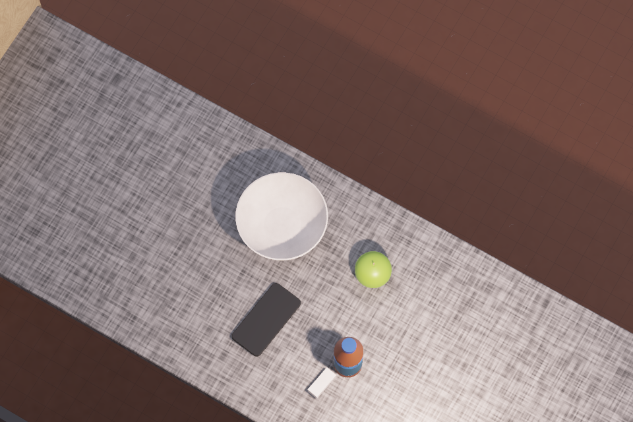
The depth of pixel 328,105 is 5.16 metres.
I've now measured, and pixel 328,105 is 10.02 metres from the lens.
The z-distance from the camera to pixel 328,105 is 10.02 metres.
